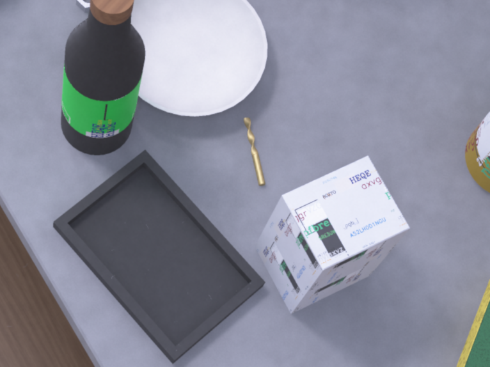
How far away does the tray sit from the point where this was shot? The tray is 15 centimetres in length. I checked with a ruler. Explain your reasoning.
Real span = 15.0 cm (given)
Endpoints: (99, 186), (219, 323)
Apparent span = √((219 − 99)² + (323 − 186)²) = 182 px
Focal length ≈ 1360 px
Depth = focal length × real span ÷ apparent span = 1360 × 15.0 ÷ 182 = 112.1 cm
